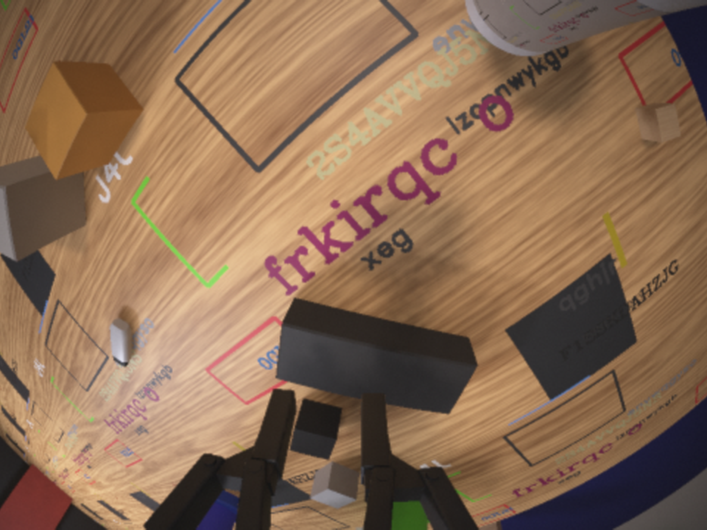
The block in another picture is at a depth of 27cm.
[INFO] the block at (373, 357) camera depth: 19cm
